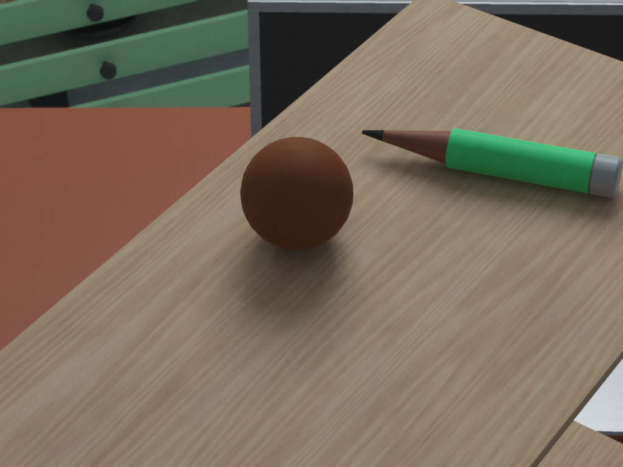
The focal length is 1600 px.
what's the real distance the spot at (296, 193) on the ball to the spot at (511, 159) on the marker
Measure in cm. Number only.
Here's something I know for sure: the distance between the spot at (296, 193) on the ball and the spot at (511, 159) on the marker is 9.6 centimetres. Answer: 9.6
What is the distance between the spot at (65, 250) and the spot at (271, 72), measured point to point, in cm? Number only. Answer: 23.2
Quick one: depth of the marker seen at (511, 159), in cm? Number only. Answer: 62.5
